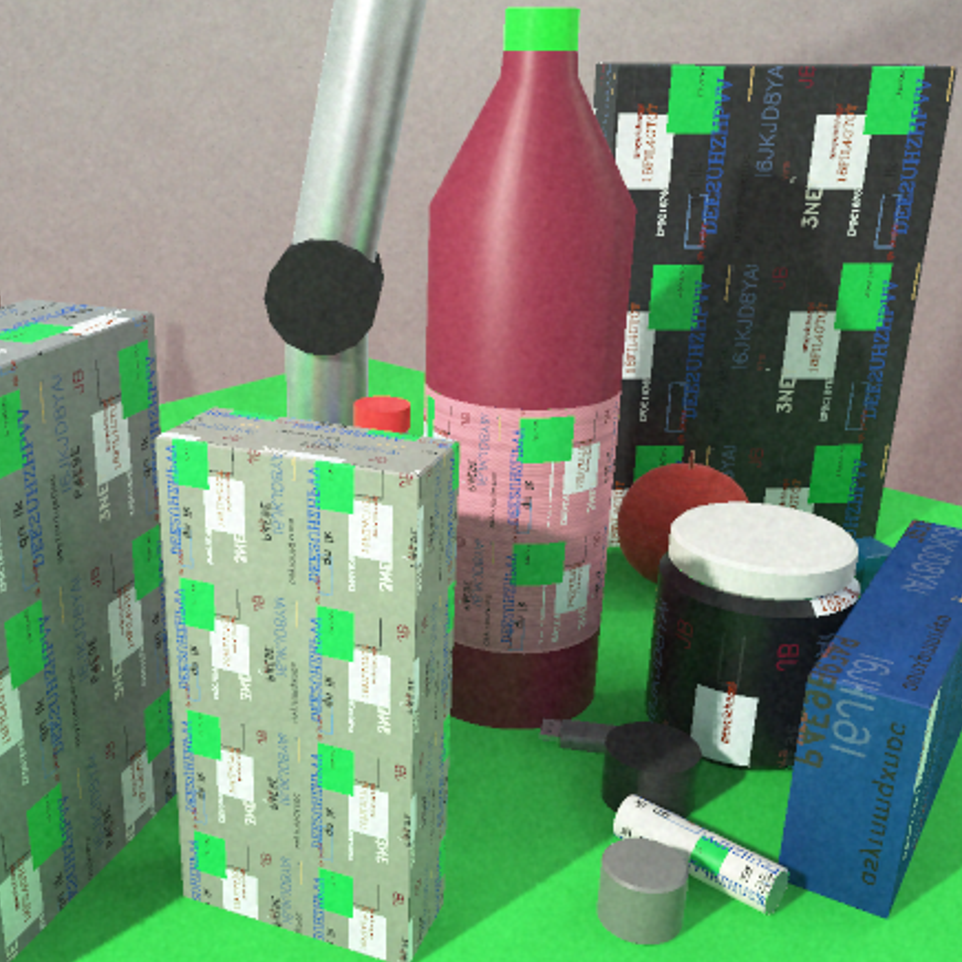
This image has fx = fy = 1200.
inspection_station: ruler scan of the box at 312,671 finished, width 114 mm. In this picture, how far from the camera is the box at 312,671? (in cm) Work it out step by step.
True size ≈ 11.4 cm (from the question)
Opposite edges: (171, 683), (448, 693)
Size in the image = √((448 - 171)² + (693 - 683)²) = 277 px
Distance from the camera = focal length · true size / size in the image = 1200 · 11.4 / 277 = 49.4 cm
